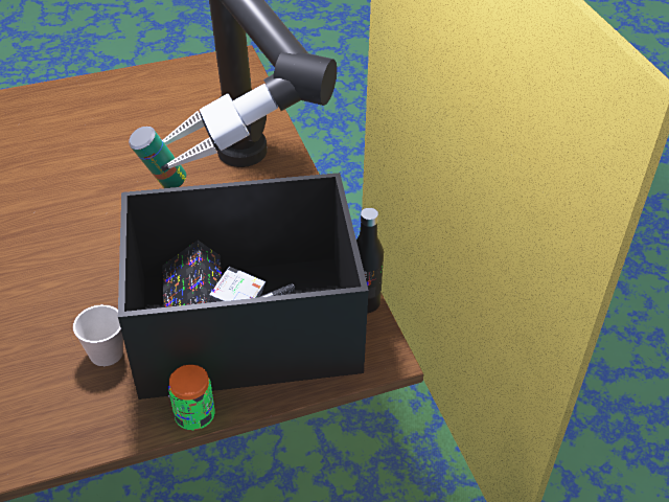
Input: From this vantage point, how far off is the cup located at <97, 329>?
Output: about 160 cm
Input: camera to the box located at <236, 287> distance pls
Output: about 158 cm
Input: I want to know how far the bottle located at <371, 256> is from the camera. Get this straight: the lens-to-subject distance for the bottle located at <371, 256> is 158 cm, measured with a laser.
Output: 158 cm
